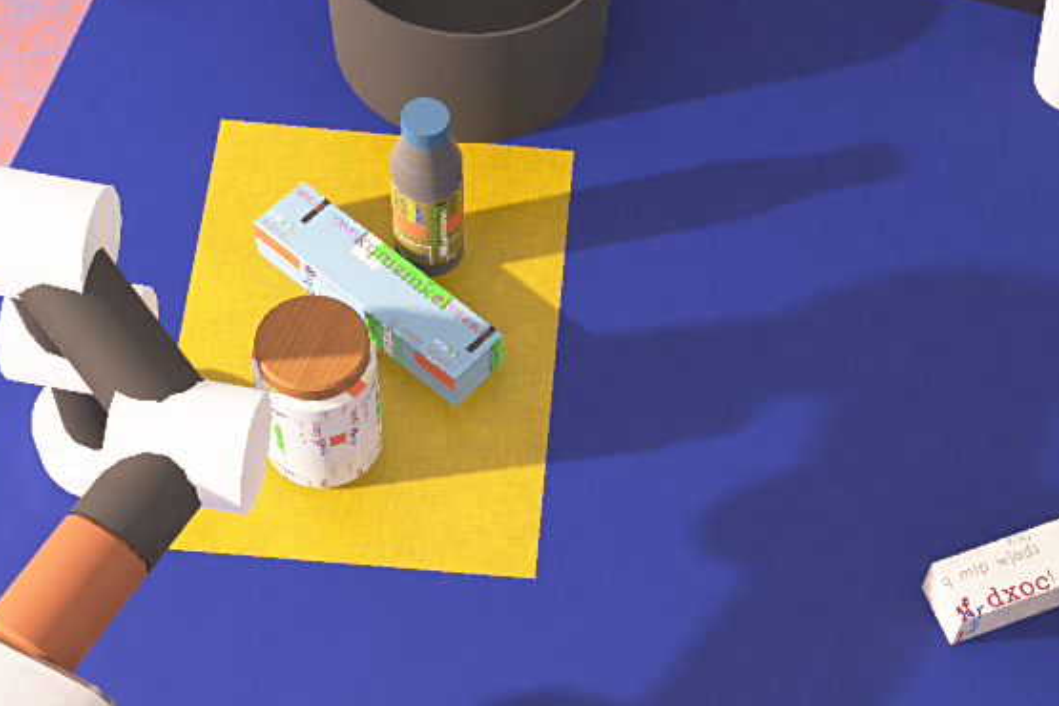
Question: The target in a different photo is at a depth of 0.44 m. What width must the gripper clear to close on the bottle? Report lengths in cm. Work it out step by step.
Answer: Distance ≈ 137.1 cm
Edge pixels: (392, 186), (462, 186)
Span in the image = 462 - 392 = 70 px
Focal length ≈ 2150 px
Actual span = distance × span in the image / focal length = 137.1 × 70 / 2150 = 4.5 cm
